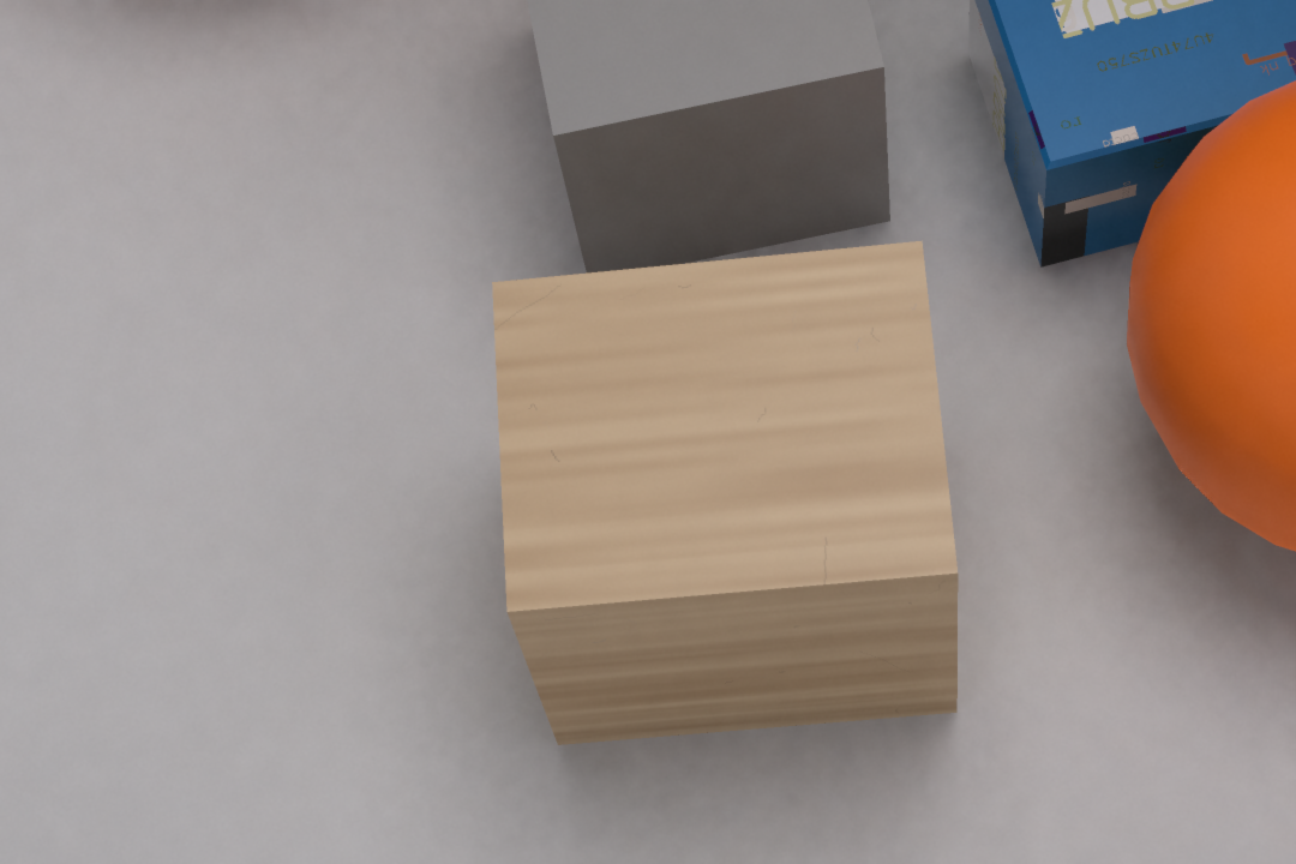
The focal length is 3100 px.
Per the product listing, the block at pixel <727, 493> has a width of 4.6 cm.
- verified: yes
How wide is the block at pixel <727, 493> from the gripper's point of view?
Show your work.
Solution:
Physical size = 4.6 cm (given)
So the width is 4.6 cm.
